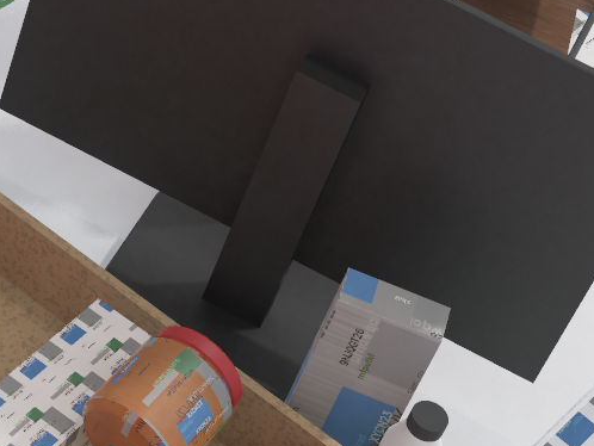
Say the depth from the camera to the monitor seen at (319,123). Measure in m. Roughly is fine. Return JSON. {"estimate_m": 1.8}
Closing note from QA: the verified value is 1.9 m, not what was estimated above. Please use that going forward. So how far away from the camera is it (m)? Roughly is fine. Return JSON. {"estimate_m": 1.9}
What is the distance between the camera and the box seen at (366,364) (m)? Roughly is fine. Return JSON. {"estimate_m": 1.9}
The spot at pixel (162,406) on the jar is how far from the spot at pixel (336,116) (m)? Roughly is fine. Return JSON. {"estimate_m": 0.3}
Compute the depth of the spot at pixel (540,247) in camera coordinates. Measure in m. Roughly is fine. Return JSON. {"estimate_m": 1.9}
